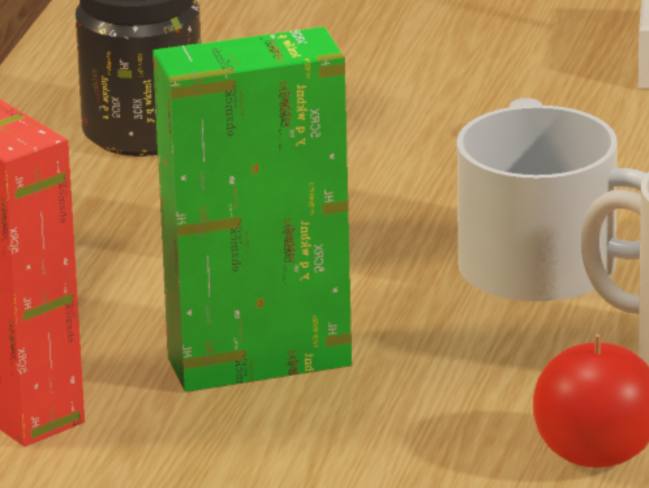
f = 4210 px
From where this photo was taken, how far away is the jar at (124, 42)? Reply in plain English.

That's 2.4 m.

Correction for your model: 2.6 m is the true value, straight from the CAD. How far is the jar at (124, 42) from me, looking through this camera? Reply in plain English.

That's 2.6 m.

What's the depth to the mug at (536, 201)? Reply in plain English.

2.44 m from the camera.

